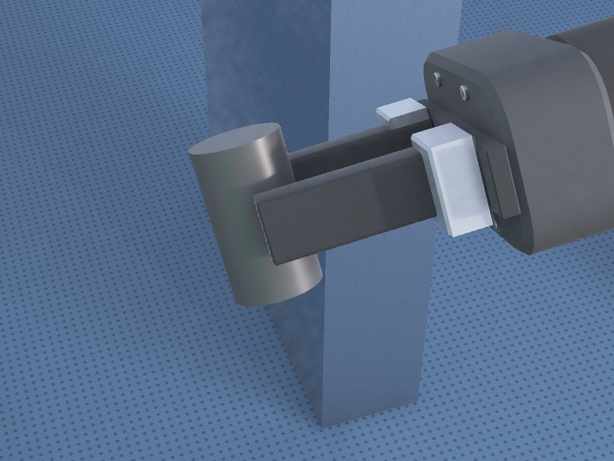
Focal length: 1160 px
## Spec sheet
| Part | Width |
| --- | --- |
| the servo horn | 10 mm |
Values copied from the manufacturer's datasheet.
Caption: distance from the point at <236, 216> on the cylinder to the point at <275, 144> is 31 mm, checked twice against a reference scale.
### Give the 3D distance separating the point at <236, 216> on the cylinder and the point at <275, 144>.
It comes to 31 mm.

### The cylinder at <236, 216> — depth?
439 mm from the camera.

